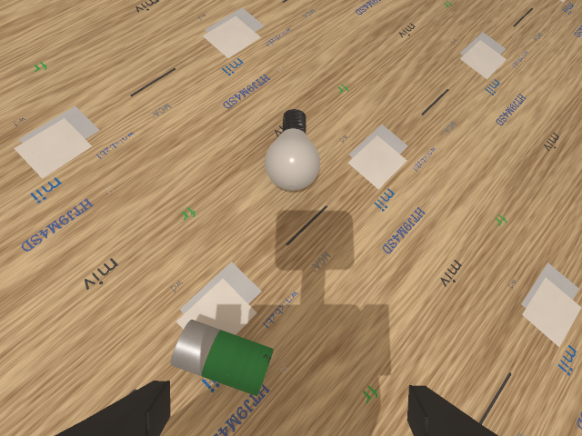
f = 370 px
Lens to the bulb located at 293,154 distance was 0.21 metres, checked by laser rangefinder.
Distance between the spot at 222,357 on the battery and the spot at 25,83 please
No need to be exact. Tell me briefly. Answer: 0.22 metres
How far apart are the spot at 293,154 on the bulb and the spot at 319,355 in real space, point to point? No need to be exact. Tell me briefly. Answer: Straight line: 0.11 metres.
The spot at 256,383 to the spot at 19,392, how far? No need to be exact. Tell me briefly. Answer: 0.11 metres
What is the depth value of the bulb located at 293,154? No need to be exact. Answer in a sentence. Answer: It's 0.21 metres away.
